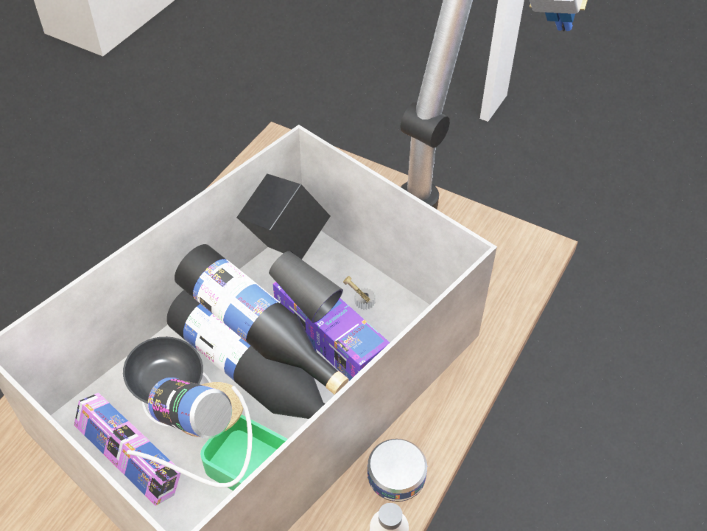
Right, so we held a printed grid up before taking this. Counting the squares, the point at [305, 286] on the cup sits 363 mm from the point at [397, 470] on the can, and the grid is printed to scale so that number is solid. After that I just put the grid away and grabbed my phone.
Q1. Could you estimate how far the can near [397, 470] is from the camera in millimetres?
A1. 1429 mm

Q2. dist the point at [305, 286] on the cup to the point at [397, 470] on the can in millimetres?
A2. 363 mm

